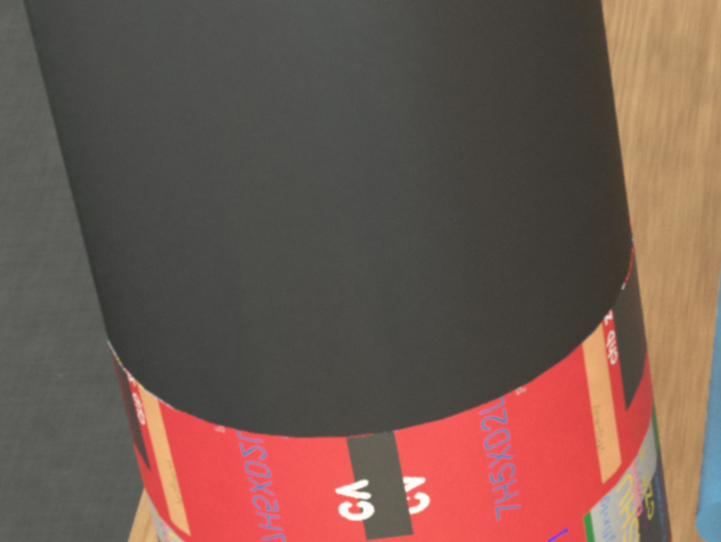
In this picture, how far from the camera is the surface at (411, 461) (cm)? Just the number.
51.9
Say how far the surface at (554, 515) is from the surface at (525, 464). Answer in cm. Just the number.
1.3
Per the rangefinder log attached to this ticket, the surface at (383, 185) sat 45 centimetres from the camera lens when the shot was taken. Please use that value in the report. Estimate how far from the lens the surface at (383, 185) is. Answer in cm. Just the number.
45
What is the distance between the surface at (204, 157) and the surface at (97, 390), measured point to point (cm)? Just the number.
156.7
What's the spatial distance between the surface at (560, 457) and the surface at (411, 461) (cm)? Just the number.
2.5
